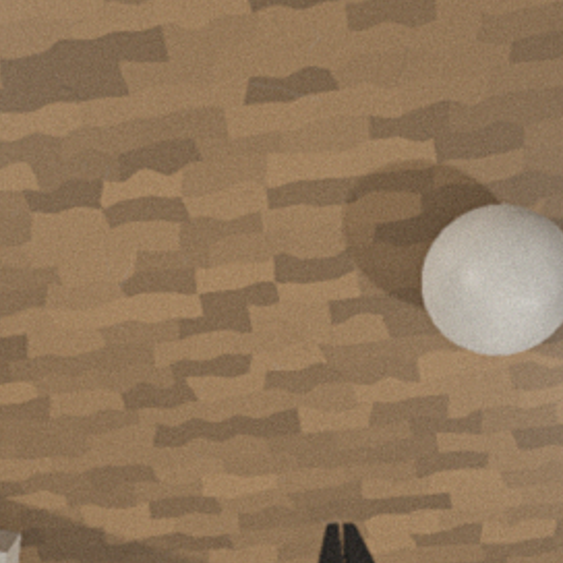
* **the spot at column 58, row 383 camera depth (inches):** 14.3
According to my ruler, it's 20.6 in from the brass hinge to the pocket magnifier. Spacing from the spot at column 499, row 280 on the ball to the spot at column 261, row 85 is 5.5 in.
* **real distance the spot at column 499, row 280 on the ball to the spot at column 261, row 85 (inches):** 5.5
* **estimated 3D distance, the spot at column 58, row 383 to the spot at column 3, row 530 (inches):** 4.1
